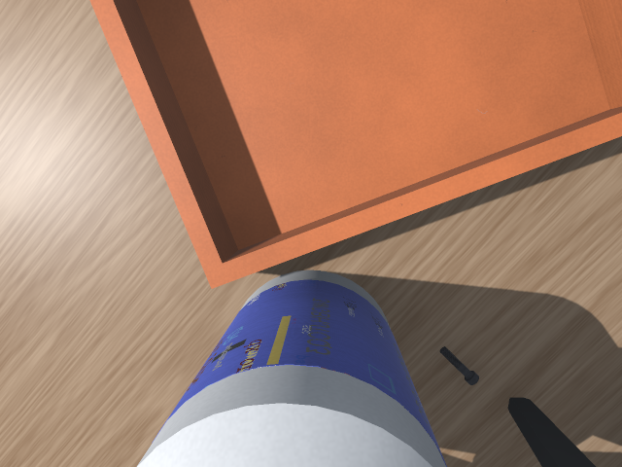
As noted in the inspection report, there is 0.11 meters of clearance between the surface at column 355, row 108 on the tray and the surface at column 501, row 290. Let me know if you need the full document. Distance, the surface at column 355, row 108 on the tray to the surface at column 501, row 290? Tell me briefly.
It's 0.11 meters.
